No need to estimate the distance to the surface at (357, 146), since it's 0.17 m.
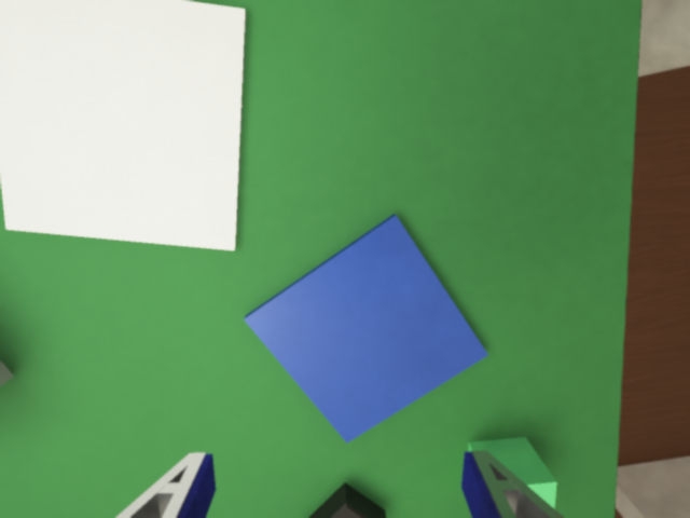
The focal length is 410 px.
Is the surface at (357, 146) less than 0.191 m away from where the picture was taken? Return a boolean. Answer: True
